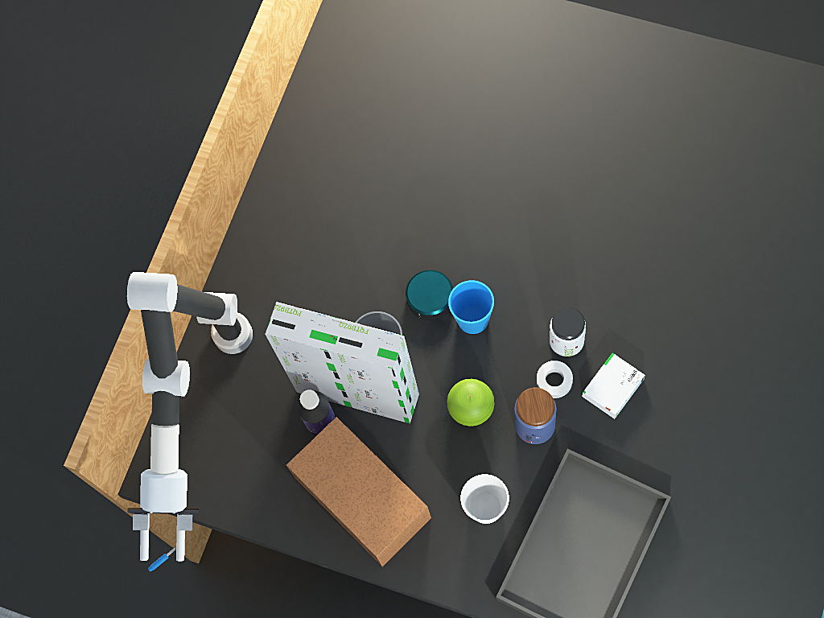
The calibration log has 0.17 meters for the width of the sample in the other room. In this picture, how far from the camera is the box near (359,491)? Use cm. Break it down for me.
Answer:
Real size ≈ 23.0 cm
Endpoints: (309, 441), (408, 540)
Size in the image = sqrt((408 - 309)^2 + (540 - 441)^2) = 140 px
Focal length ≈ 1420 px
Depth = focal length * real size / size in the image = 1420 * 23.0 / 140 = 233.3 cm
